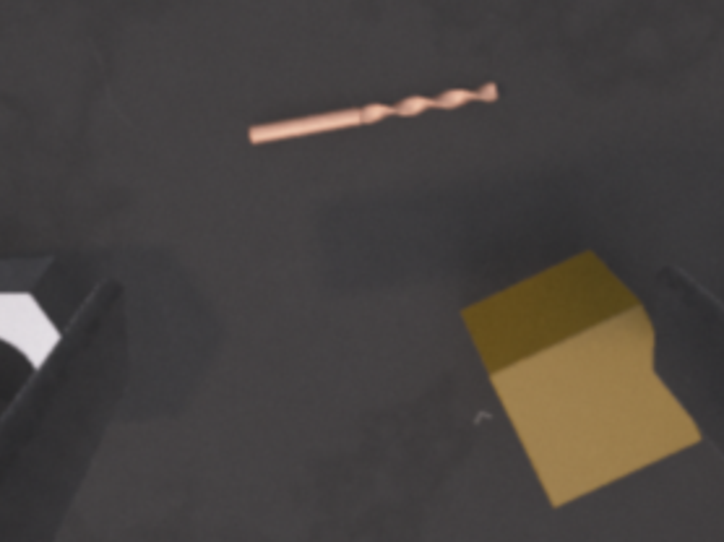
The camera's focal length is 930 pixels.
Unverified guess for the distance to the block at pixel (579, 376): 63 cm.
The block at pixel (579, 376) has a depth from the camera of 17.4 cm.
